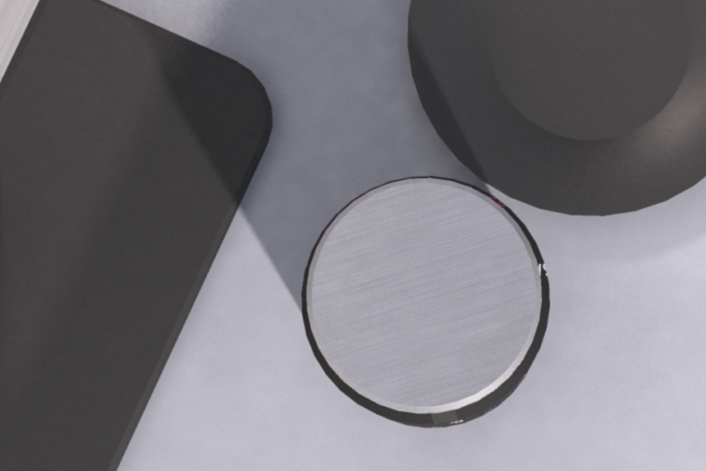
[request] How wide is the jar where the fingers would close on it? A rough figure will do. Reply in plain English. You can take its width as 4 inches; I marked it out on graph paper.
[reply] Width-wise, the jar comes in at 4 inches.
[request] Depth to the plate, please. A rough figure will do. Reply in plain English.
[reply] The plate has a depth from the camera of 34 inches.
